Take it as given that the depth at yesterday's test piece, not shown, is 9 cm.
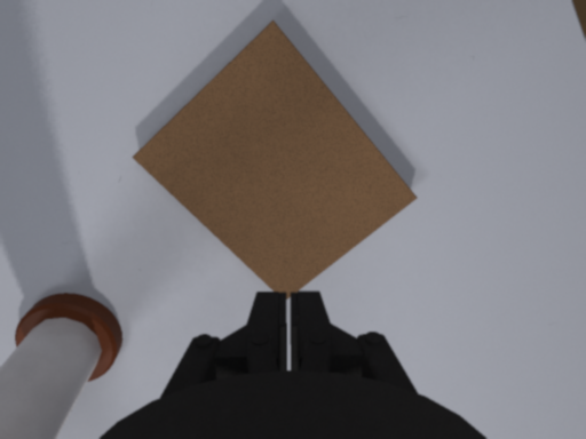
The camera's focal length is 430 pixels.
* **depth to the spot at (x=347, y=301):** 41 cm
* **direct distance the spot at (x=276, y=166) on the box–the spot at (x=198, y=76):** 9 cm
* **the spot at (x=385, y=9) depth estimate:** 32 cm
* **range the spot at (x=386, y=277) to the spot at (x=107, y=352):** 27 cm
